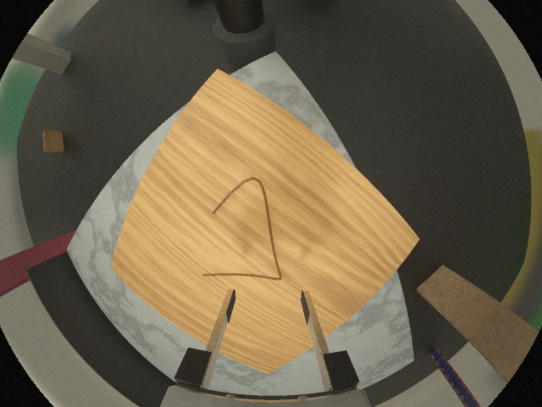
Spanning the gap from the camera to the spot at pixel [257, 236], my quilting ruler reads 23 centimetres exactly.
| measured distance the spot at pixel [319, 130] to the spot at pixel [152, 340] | 53 centimetres |
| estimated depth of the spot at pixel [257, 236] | 23 centimetres |
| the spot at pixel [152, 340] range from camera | 28 centimetres |
